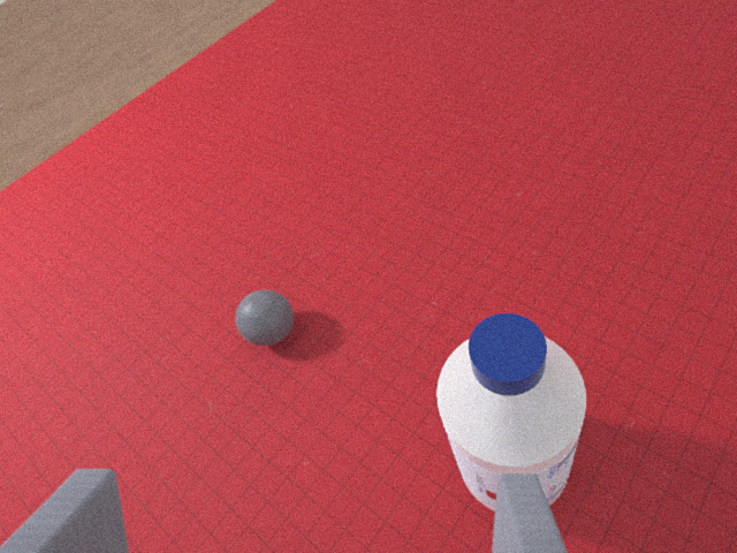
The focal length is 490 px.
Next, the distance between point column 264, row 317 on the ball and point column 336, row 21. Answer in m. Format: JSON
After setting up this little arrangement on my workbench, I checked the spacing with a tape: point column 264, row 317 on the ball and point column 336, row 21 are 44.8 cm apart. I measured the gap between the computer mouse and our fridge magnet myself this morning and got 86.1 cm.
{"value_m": 0.448}
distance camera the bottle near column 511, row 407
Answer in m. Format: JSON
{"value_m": 0.167}
